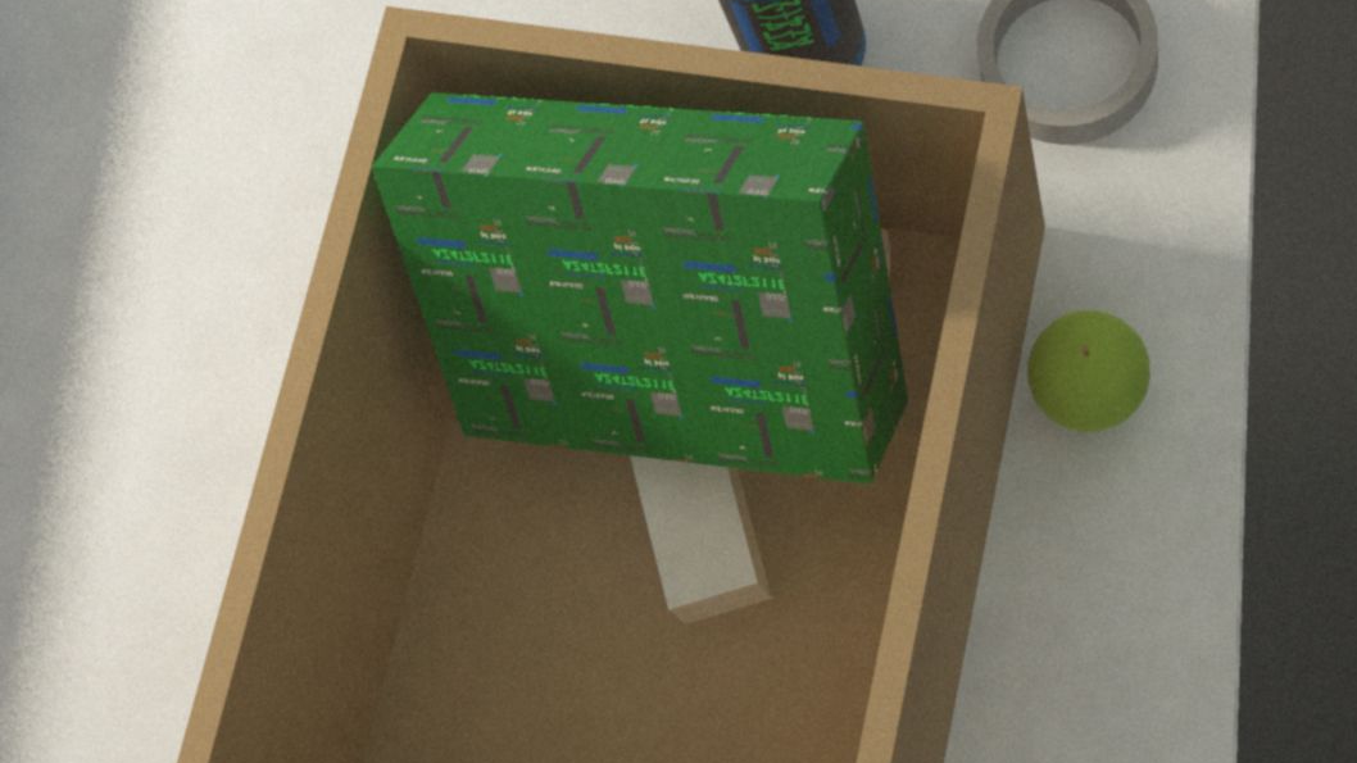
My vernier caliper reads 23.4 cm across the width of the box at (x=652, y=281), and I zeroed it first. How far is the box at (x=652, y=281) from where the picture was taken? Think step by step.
True size ~ 23.4 cm (from the question)
Opposite edges: (408, 272), (891, 304)
Size in the image = sqrt((891 - 408)**2 + (304 - 272)**2) = 484 px
Focal length ~ 2160 px
Distance from the camera = focal length * true size / size in the image = 2160 * 23.4 / 484 = 104.4 cm
